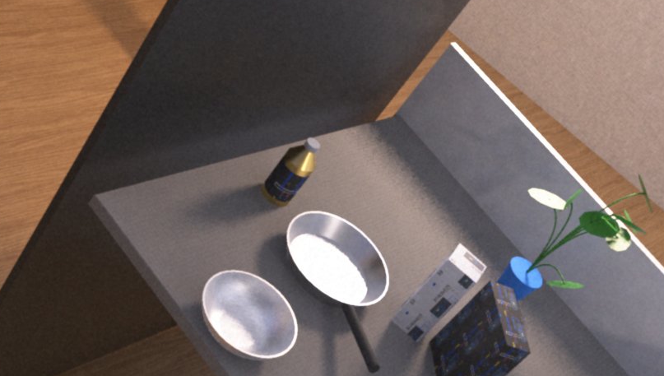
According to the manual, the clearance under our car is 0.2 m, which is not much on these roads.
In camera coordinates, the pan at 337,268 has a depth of 2.2 m.
